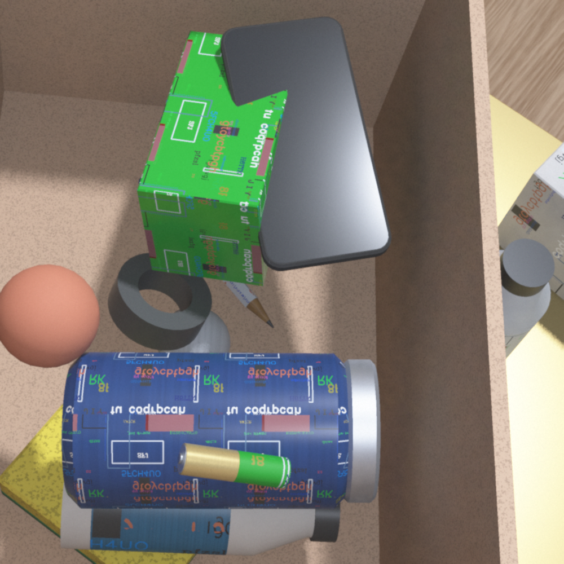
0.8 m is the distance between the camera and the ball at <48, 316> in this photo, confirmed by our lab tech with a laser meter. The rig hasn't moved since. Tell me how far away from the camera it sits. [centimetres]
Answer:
80
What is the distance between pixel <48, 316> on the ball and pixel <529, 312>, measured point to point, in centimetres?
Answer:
38.1
